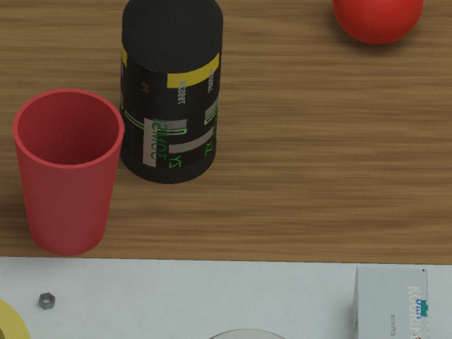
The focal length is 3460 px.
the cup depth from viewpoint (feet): 7.1
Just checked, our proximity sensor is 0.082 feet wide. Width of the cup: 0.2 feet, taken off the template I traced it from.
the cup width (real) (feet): 0.2
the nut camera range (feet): 7.1
